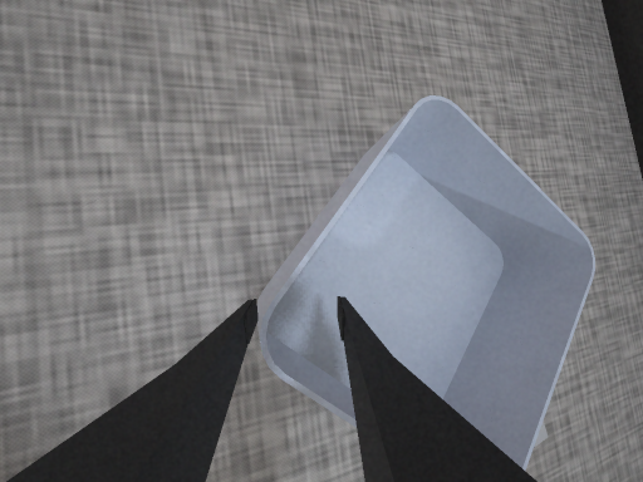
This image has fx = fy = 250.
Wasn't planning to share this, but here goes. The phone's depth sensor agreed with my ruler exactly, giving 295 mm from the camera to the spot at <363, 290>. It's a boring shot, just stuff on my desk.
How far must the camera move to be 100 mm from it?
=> 195 mm.
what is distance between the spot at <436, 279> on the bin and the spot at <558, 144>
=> Approx. 349 mm.
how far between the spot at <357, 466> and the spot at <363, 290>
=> Approx. 191 mm.
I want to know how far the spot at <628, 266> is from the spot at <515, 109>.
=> Approx. 351 mm.
